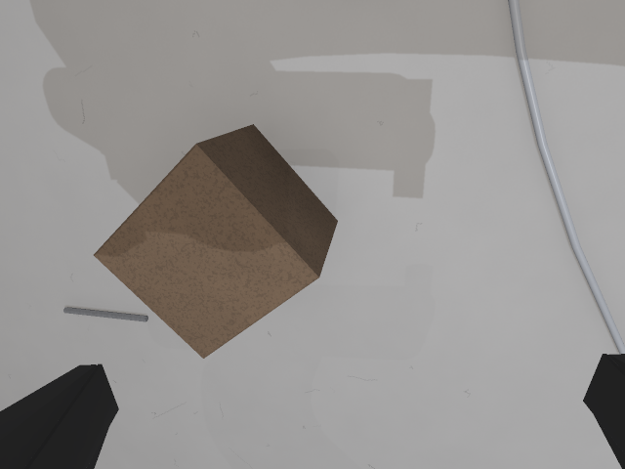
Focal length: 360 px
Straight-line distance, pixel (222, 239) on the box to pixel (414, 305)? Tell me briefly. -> roughly 11.8 centimeters
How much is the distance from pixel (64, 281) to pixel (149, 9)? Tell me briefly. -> That's roughly 17.9 centimeters.
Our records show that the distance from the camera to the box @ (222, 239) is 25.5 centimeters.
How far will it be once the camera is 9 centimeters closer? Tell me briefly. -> That would be 16.5 centimeters.
